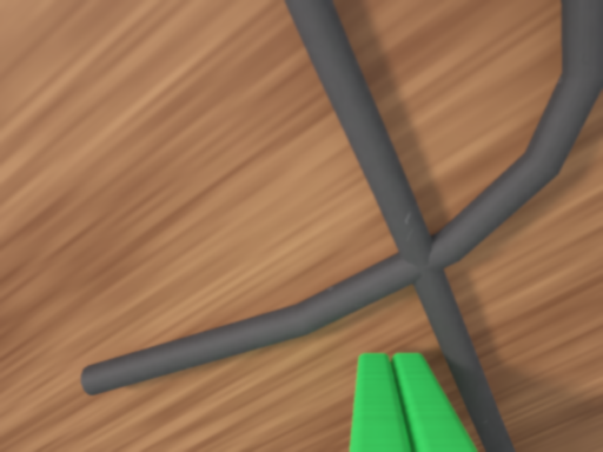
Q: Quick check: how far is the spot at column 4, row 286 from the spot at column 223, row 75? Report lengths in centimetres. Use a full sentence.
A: A string stretched from the spot at column 4, row 286 to the spot at column 223, row 75 would measure 5.6 cm.
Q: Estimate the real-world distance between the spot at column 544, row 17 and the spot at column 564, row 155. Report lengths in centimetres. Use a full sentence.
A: The spot at column 544, row 17 and the spot at column 564, row 155 are 1.9 cm apart.
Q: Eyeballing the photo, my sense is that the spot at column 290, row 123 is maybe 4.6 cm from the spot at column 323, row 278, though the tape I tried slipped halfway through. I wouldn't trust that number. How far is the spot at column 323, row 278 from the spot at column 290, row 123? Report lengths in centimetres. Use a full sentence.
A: From the spot at column 323, row 278 to the spot at column 290, row 123 it is 2.8 cm.
